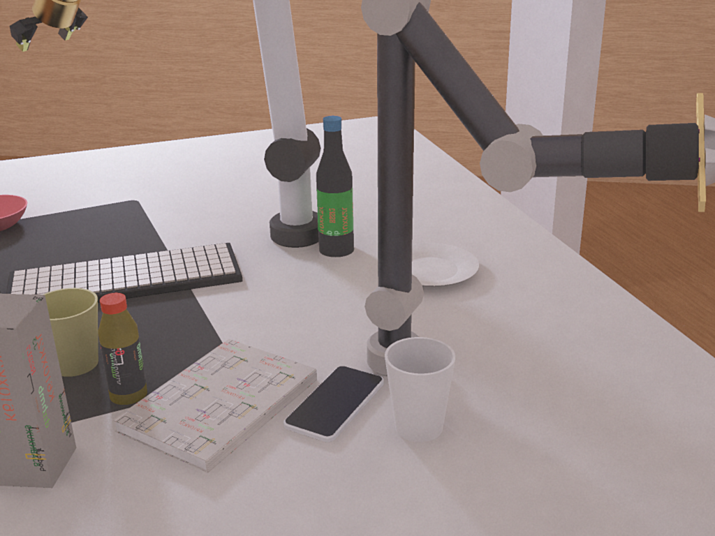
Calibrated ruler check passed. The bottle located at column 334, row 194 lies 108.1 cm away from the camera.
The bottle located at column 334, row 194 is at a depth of 108.1 cm.
